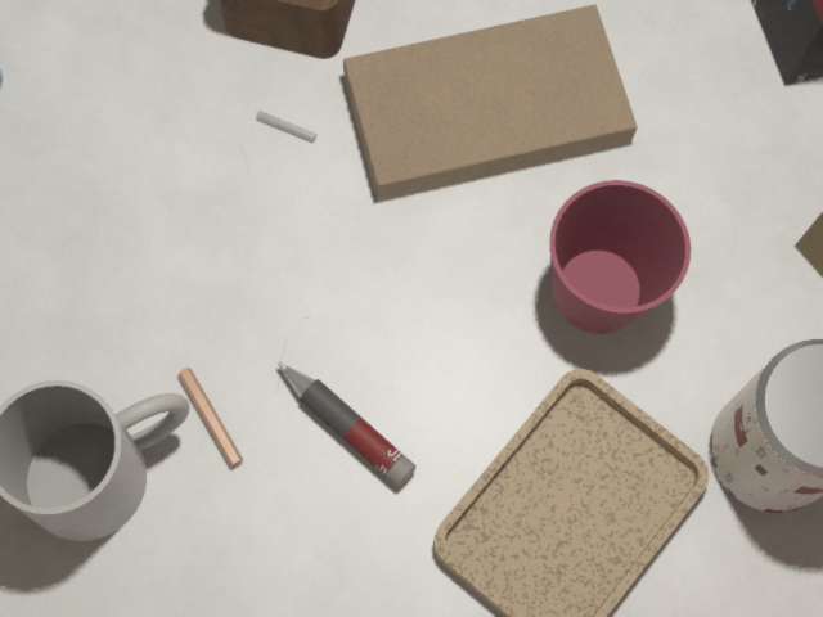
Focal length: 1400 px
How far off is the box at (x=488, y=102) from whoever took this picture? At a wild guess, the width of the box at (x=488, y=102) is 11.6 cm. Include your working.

Actual span ≈ 9.1 cm
Edges: (474, 31), (506, 172)
Span in pixels = √((506 - 474)² + (172 - 31)²) = 145 px
Depth = focal length · actual span / span in pixels = 1400 · 9.1 / 145 = 87.9 cm
